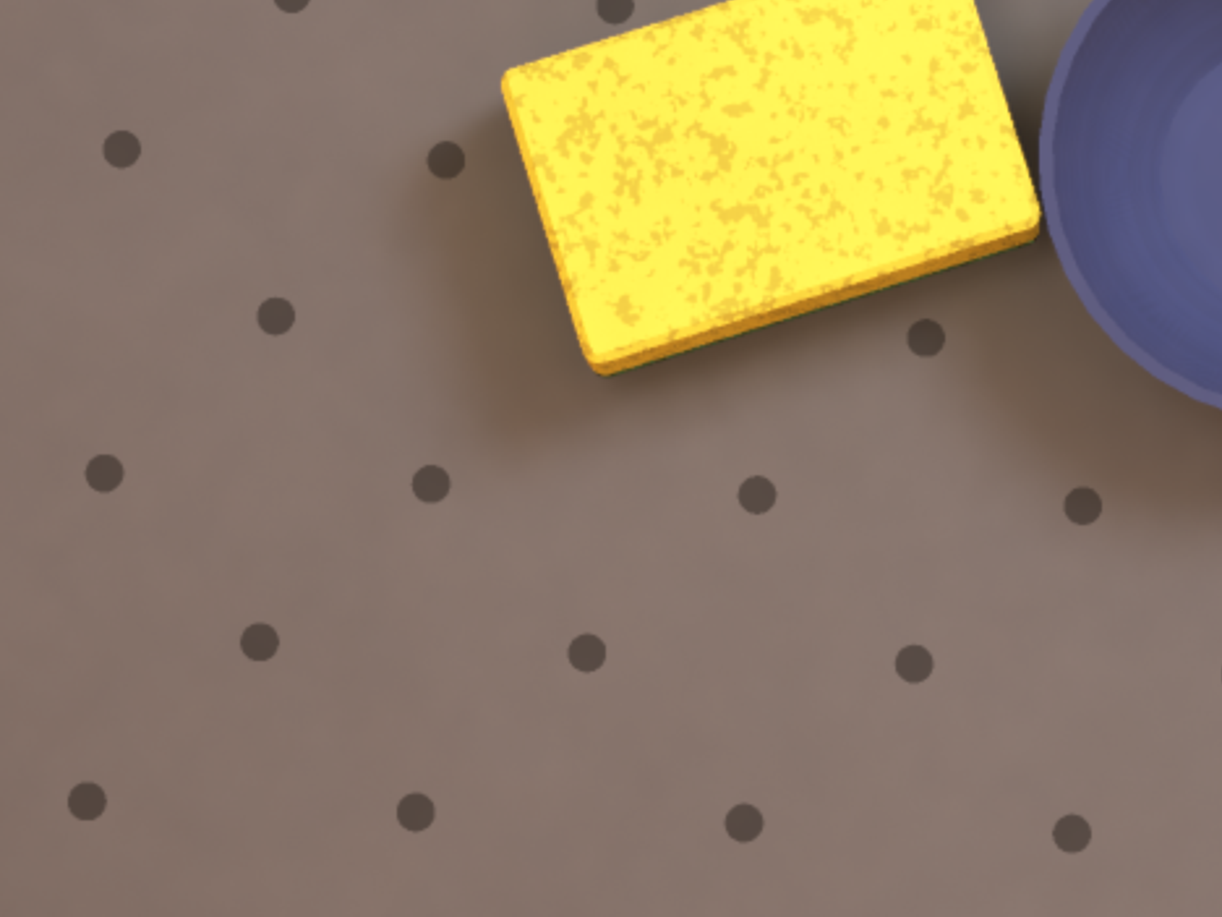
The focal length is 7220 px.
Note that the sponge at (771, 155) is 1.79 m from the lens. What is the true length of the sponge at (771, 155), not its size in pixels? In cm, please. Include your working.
Depth ≈ 179.0 cm (given)
Edges: (546, 227), (999, 84)
Size in the image = √((999 − 546)² + (227 − 84)²) = 475 px
Real size = depth × size in the image ÷ focal length = 179.0 × 475 ÷ 7220 = 11.8 cm
